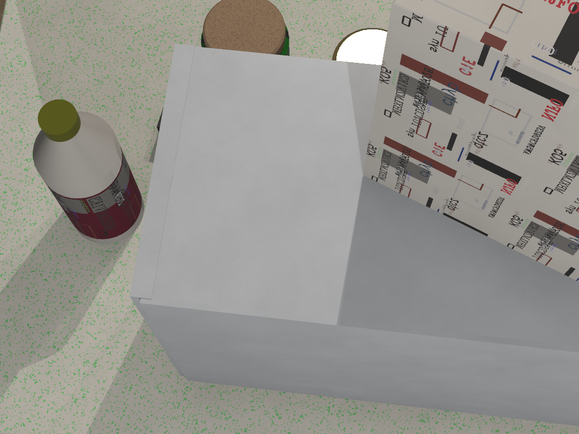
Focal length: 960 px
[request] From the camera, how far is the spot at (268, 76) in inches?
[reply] 25.8
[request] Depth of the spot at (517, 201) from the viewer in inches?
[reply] 21.6
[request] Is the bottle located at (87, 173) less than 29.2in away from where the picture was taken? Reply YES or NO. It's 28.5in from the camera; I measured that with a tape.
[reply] YES
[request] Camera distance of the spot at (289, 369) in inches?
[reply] 28.1
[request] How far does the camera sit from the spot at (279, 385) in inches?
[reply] 30.8
